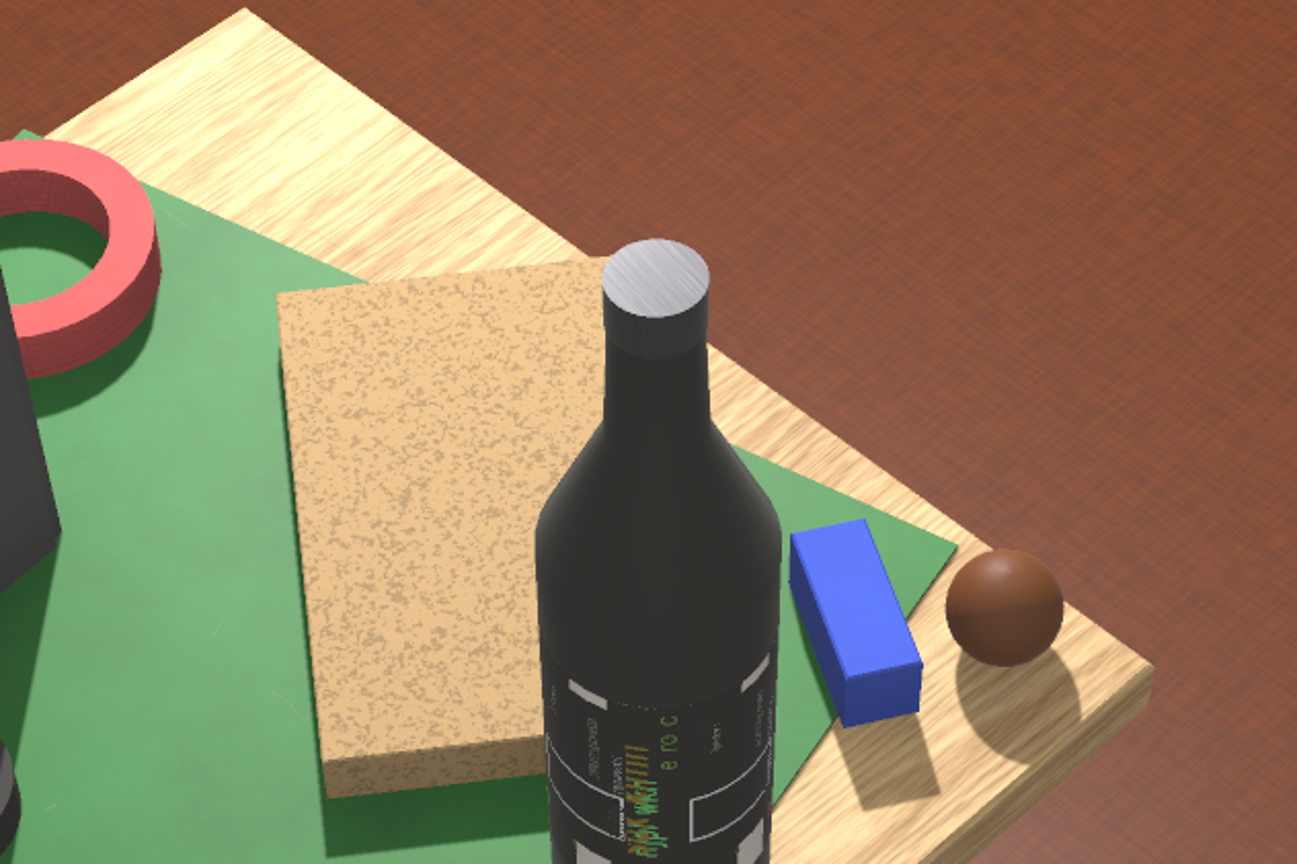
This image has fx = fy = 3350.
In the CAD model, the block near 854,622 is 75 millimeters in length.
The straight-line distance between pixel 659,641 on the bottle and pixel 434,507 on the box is 260 millimeters.
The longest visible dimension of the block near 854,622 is 75 millimeters.
